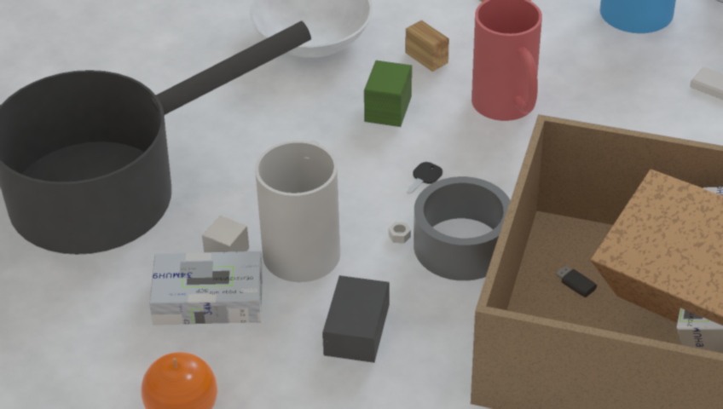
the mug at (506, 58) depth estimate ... 1.55 m
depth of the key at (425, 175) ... 1.54 m
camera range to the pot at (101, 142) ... 1.59 m
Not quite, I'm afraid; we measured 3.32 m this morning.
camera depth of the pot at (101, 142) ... 3.32 m
